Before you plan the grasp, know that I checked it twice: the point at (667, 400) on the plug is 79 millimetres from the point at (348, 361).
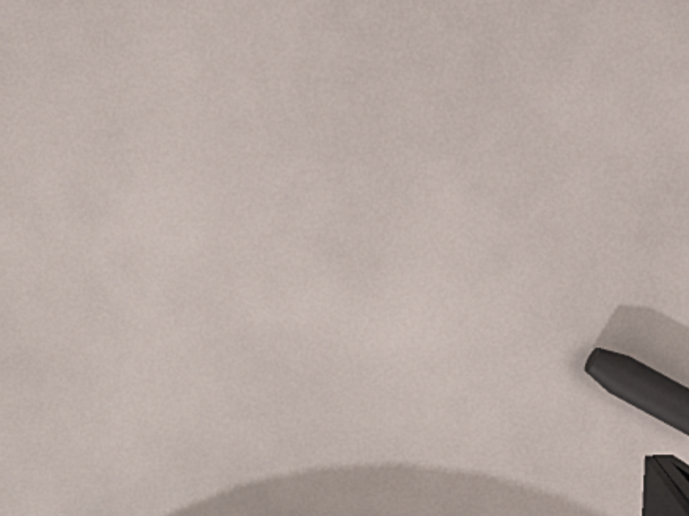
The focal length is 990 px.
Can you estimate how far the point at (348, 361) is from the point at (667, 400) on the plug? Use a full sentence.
A straight line from the point at (667, 400) on the plug to the point at (348, 361) would be 79 millimetres long.
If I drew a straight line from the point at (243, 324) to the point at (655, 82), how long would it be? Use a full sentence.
The direct distance between the point at (243, 324) and the point at (655, 82) works out to 117 millimetres.
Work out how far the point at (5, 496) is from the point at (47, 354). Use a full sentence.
A string stretched from the point at (5, 496) to the point at (47, 354) would measure 42 millimetres.
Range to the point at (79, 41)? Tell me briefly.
The point at (79, 41) sits 240 millimetres from the camera.
